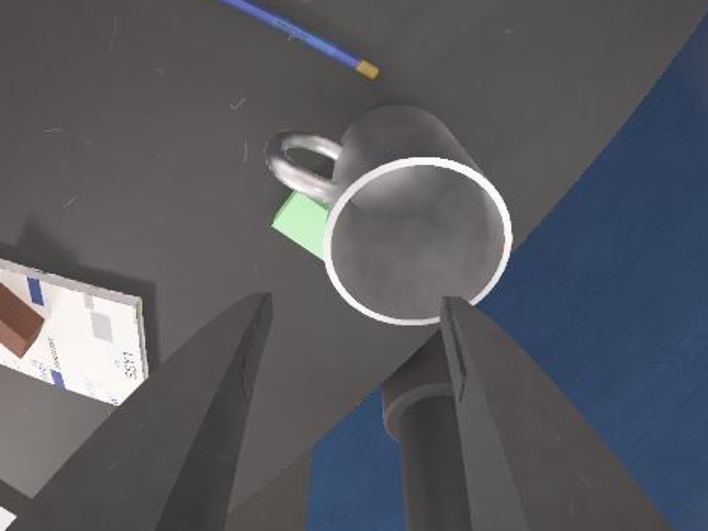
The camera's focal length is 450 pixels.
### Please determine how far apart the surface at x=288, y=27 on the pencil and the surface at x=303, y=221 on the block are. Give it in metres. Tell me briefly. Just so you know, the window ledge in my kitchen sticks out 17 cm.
Just about 0.116 m.

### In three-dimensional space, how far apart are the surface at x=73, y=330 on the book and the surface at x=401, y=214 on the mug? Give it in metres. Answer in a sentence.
It's about 0.293 m.

